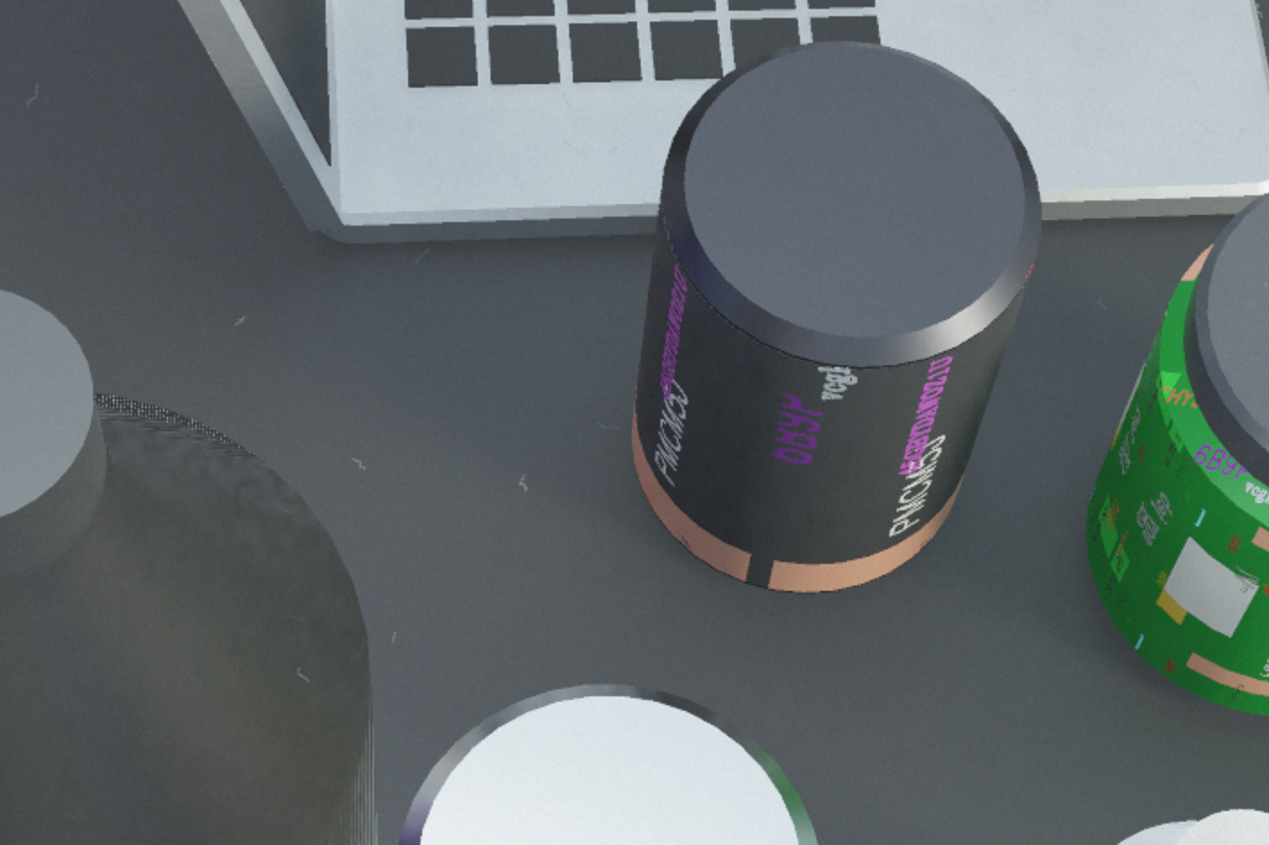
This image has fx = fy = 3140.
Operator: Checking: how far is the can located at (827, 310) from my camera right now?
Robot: 591 millimetres
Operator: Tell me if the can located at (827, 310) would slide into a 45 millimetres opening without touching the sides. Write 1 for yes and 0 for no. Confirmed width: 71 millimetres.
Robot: 0
